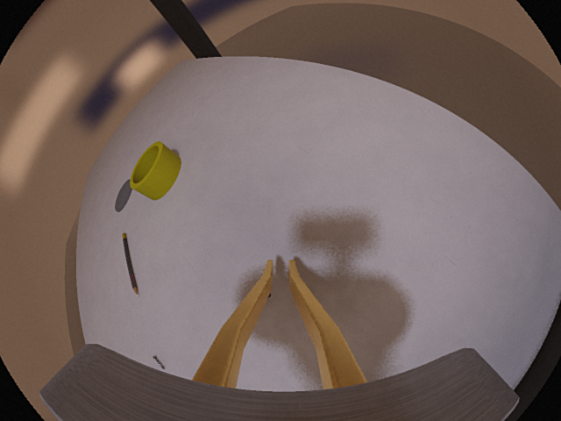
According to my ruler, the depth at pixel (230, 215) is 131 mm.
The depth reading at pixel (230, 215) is 131 mm.
